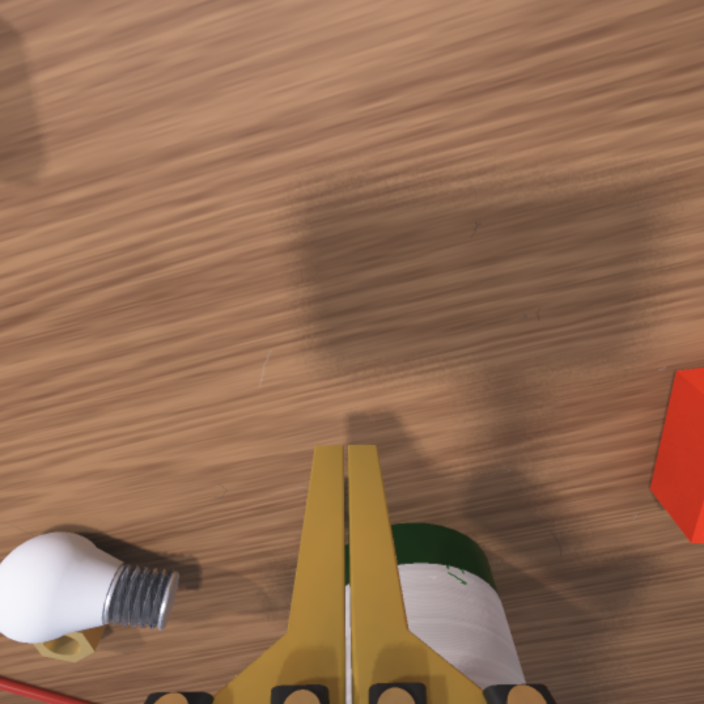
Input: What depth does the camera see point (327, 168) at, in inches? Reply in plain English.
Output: It's about 3.9 inches away.
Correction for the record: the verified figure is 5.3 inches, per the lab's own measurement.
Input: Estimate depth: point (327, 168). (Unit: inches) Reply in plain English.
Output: It's 5.3 inches away.
